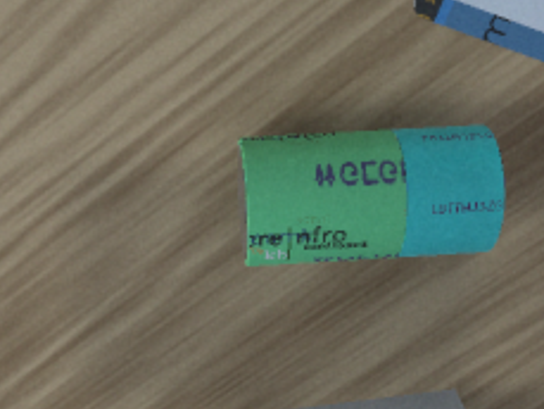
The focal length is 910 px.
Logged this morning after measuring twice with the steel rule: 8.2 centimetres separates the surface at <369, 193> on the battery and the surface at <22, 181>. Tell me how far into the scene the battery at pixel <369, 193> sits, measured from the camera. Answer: 19.5 centimetres
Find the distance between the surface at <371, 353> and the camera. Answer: 24.8 centimetres
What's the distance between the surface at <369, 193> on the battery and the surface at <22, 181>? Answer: 8.2 centimetres
